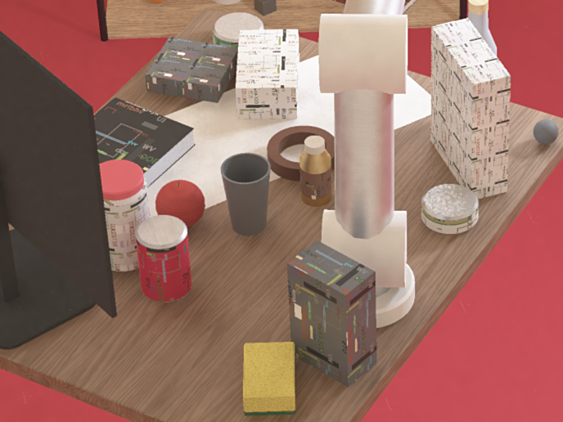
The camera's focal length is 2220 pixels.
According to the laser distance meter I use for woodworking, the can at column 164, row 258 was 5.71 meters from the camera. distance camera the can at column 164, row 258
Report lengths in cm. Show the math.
Distance from the camera ≈ 571.0 cm, as given
No estimate is needed, so the answer is 571.0 cm.
